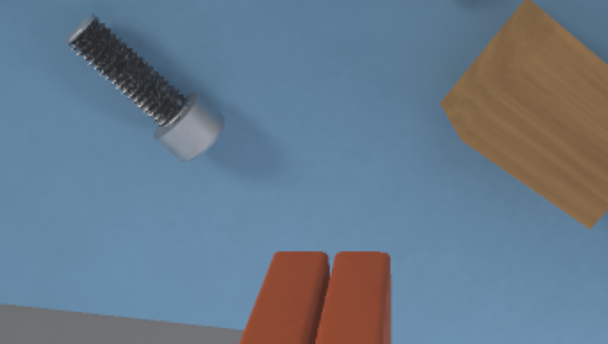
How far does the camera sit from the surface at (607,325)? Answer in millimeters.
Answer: 255mm
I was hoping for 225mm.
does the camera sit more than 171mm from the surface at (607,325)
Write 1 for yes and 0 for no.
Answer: 1
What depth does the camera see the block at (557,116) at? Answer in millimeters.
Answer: 191mm
